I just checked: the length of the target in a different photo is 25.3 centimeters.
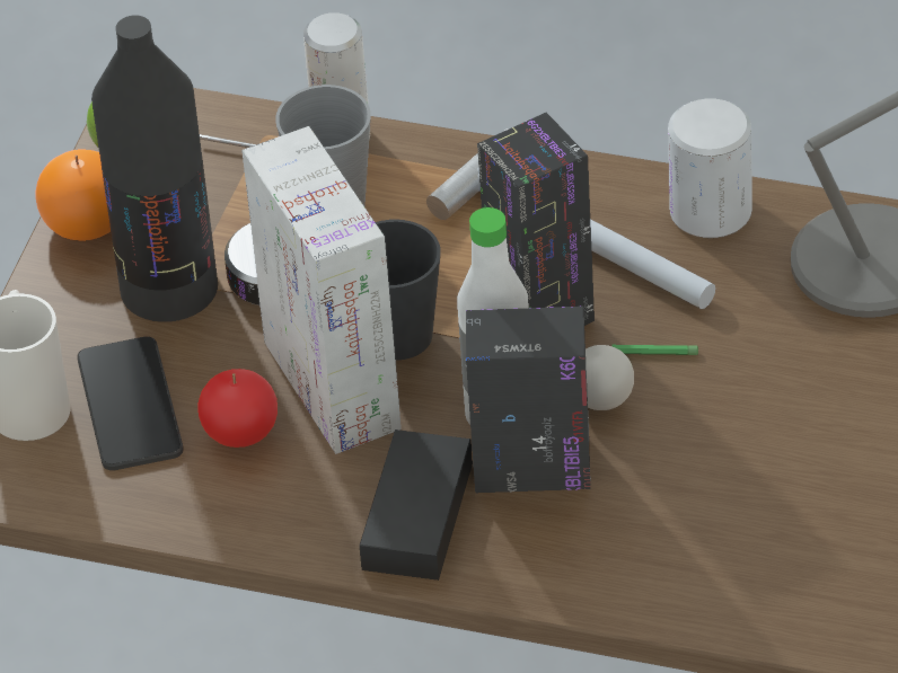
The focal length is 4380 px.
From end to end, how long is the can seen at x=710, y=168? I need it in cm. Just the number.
12
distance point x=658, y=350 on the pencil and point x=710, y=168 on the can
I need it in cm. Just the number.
17
